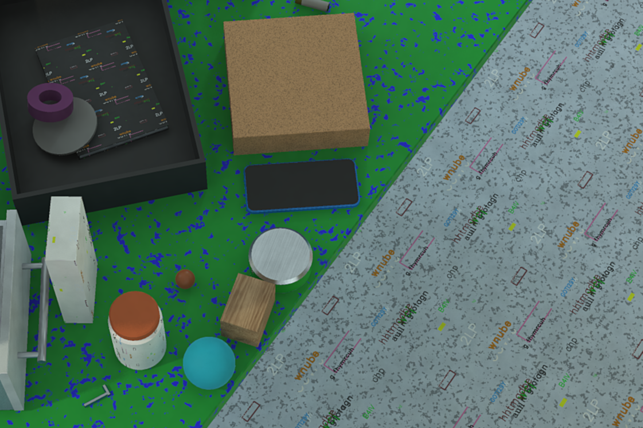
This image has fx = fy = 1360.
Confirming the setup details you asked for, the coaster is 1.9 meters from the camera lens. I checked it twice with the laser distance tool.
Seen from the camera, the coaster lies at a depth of 1.9 meters.
